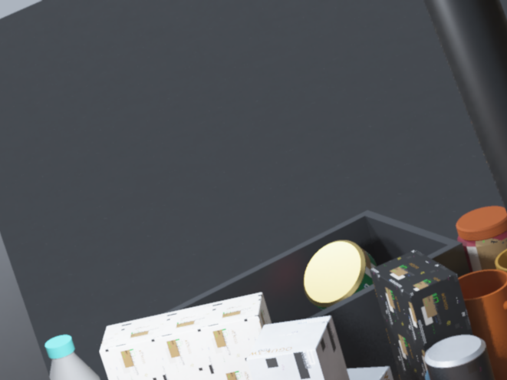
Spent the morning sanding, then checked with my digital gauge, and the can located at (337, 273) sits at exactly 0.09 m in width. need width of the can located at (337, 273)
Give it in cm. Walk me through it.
Physical size ≈ 9.0 cm (from the question)
There's nothing to calculate: the width is 9.0 cm.
